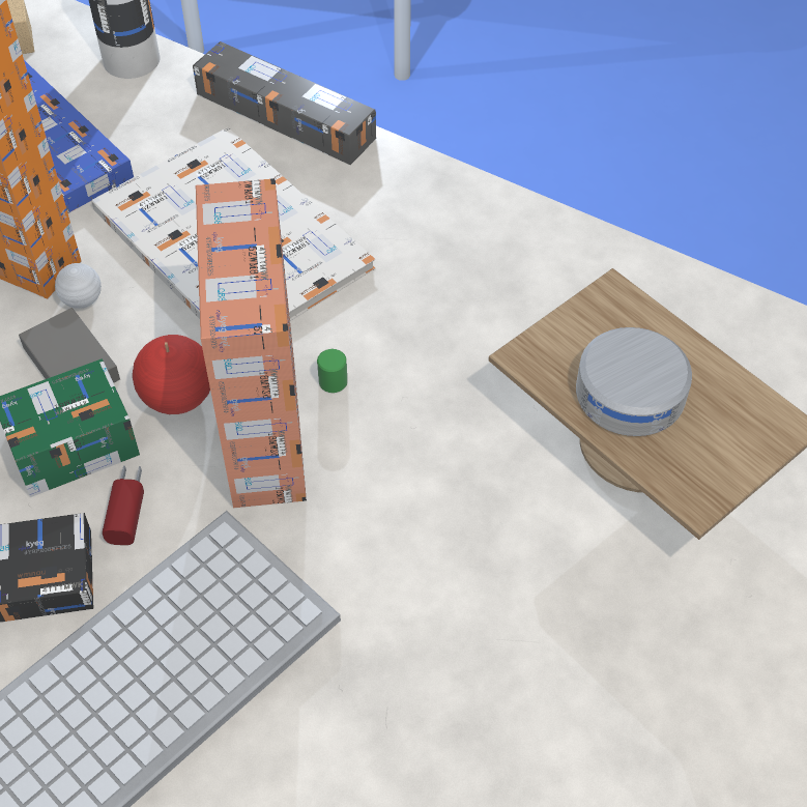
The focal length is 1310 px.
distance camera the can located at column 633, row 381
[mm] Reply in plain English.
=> The can located at column 633, row 381 sits 989 mm from the camera.
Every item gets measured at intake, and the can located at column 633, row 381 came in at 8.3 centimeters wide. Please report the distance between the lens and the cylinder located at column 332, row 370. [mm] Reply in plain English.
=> The cylinder located at column 332, row 370 is at a depth of 1096 mm.
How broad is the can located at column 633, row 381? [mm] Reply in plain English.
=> Measured across, the can located at column 633, row 381 comes to 83 mm.
